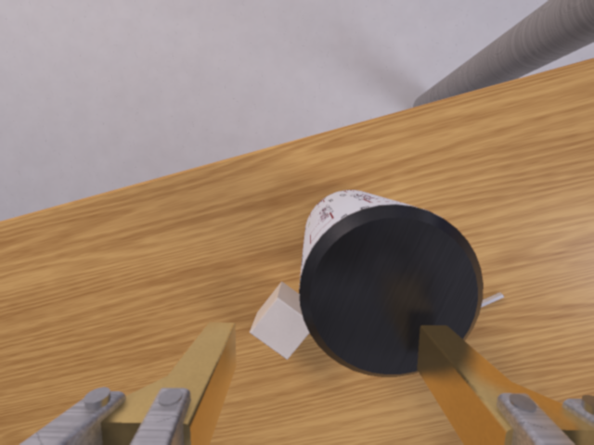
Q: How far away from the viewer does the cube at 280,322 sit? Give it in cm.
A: 20.2 cm
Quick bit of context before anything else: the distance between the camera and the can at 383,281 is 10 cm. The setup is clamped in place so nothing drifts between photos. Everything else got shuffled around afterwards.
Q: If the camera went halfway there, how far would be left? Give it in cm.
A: 5 cm
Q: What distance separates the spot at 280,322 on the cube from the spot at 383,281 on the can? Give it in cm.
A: 11.5 cm
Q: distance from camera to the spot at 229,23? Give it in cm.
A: 98.2 cm
